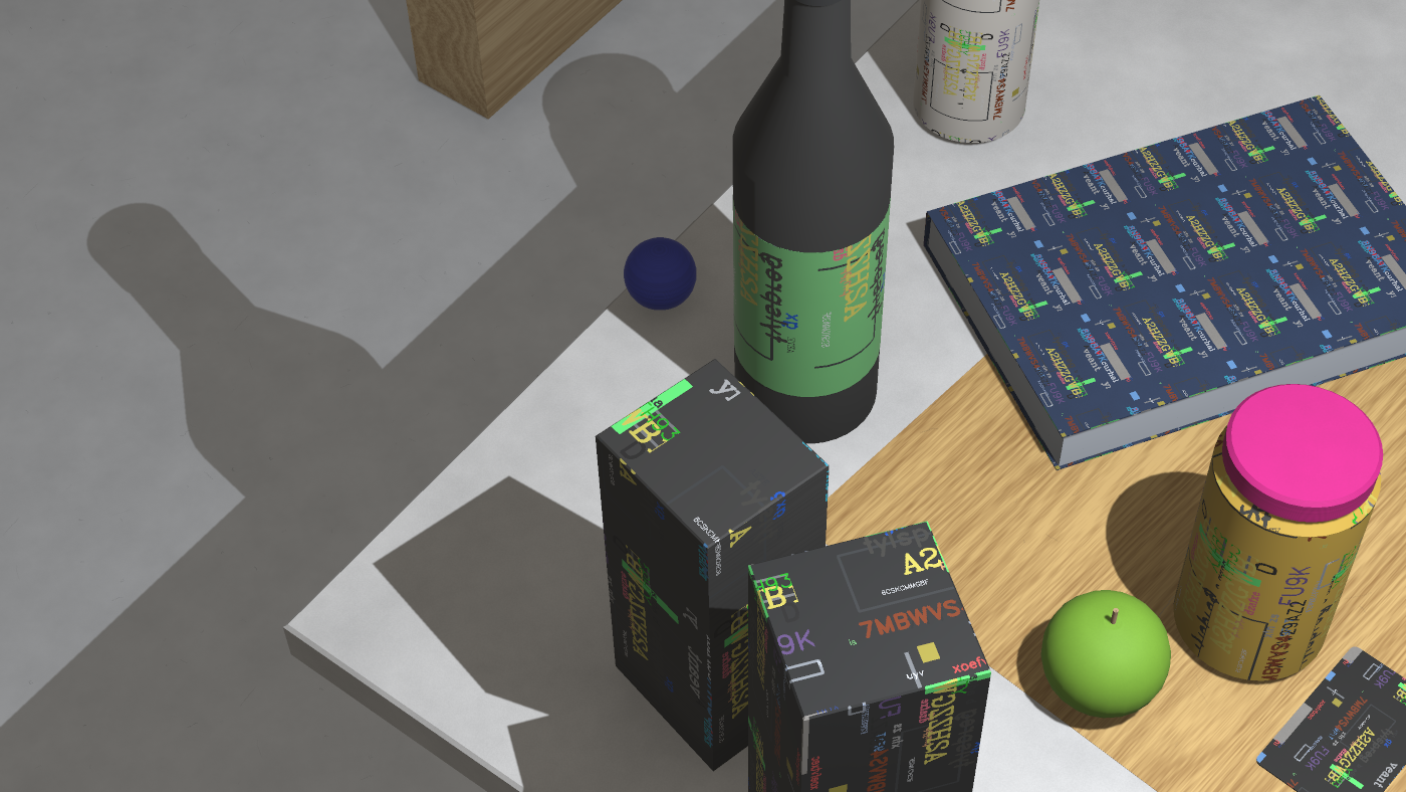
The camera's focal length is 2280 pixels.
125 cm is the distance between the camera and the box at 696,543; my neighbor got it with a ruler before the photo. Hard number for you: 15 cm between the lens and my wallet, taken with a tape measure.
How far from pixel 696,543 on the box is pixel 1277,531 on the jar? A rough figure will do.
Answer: 35 cm.
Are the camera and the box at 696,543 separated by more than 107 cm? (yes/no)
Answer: Yes.
